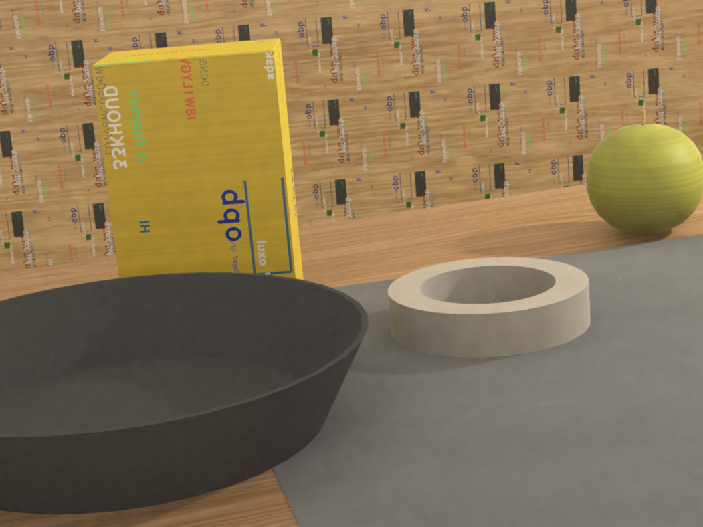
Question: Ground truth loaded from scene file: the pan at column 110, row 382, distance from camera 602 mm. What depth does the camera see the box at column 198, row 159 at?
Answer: The depth of the box at column 198, row 159 is 643 mm.

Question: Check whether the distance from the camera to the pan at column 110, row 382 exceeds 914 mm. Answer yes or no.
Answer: no

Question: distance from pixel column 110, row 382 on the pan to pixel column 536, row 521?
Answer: In the real scene, pixel column 110, row 382 on the pan and pixel column 536, row 521 are separated by 221 mm, point to point.

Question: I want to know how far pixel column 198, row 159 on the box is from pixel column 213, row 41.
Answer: Taking depth into account, pixel column 198, row 159 on the box and pixel column 213, row 41 are 2431 mm apart.

